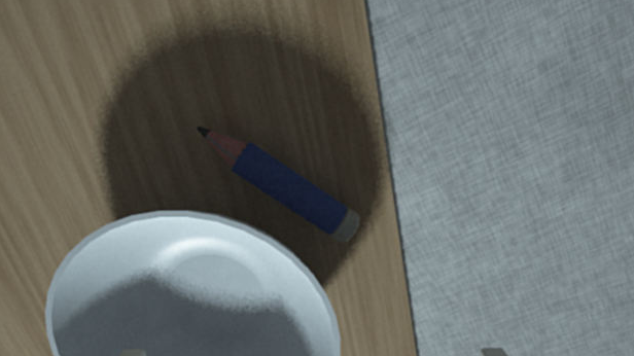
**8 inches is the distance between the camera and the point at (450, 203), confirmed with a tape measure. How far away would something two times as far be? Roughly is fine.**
16 inches

